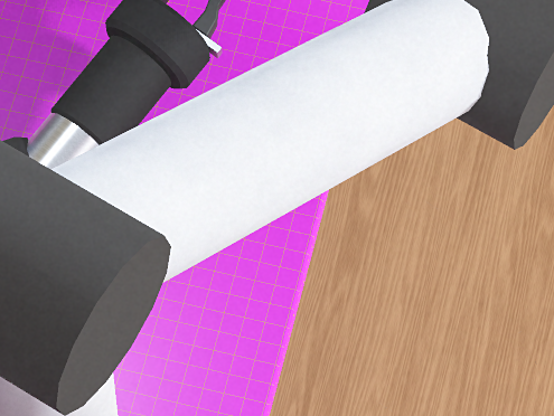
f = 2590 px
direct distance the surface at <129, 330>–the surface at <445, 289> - 1.5 m
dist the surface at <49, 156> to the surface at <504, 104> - 0.4 m
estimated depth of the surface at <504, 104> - 1.6 m
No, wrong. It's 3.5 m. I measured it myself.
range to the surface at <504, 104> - 3.5 m
